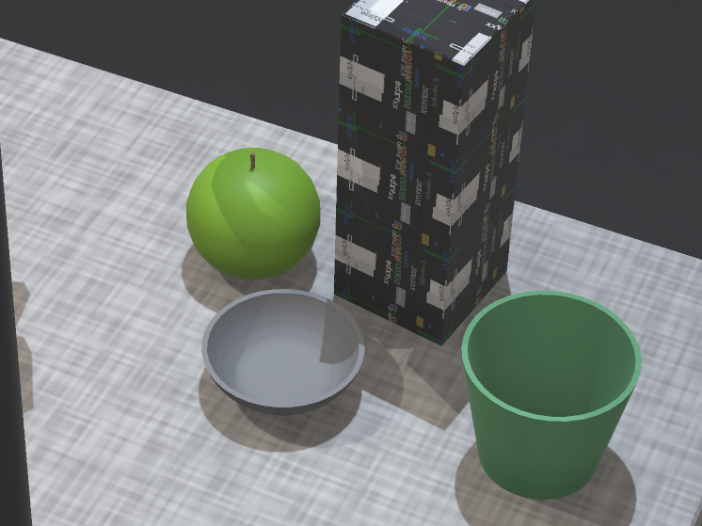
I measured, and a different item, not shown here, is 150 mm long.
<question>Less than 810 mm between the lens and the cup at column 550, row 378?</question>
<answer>No</answer>
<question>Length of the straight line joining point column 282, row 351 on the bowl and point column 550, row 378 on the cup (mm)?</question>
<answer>Approximately 149 mm</answer>
